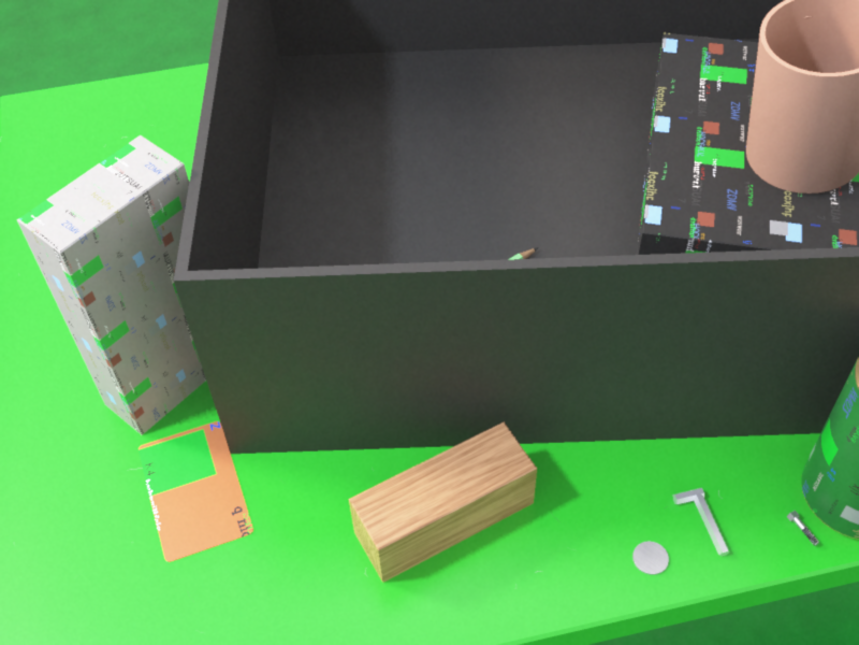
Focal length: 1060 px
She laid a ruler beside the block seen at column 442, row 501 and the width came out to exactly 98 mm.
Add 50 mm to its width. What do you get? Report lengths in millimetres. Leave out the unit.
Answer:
148
